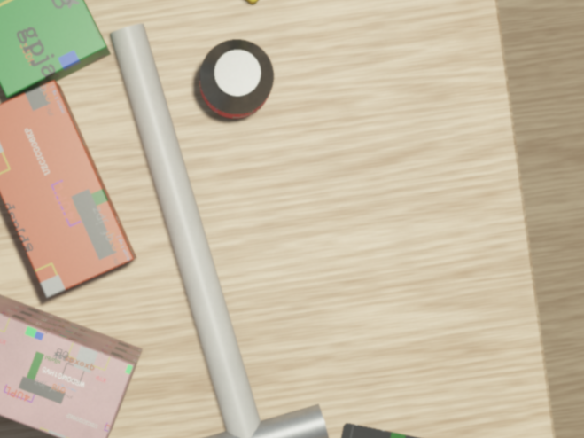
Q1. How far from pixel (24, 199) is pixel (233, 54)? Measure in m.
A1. Approximately 0.18 metres

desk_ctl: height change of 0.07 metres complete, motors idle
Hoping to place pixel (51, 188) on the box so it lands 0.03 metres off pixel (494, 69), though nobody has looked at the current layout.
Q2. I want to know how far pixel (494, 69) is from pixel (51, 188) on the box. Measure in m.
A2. Approximately 0.33 metres

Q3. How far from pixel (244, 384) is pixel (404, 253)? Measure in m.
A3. Approximately 0.15 metres

